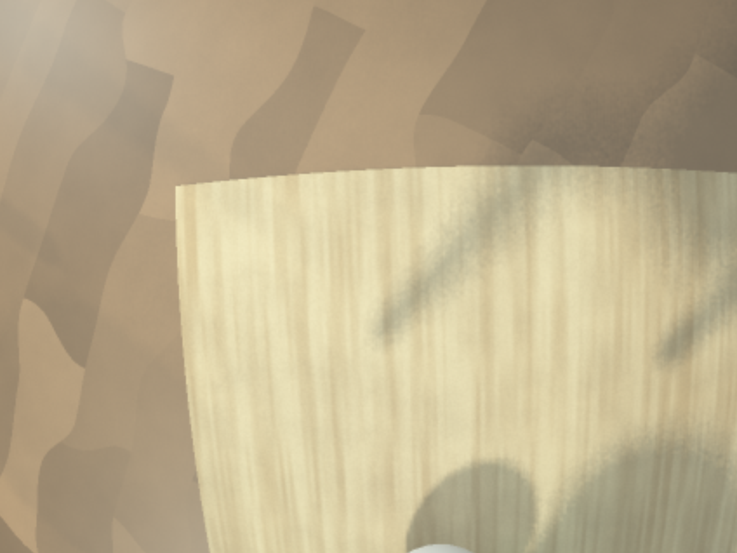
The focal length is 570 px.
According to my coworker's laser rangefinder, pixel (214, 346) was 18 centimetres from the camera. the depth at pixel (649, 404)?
roughly 16.2 centimetres
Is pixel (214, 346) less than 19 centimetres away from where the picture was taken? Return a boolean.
true
